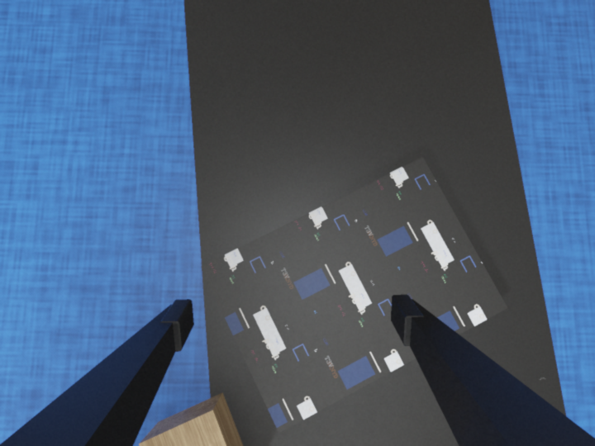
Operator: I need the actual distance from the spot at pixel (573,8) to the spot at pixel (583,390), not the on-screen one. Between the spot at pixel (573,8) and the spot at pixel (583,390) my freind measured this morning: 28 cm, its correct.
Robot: 28 cm
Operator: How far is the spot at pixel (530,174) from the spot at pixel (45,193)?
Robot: Around 34.2 cm
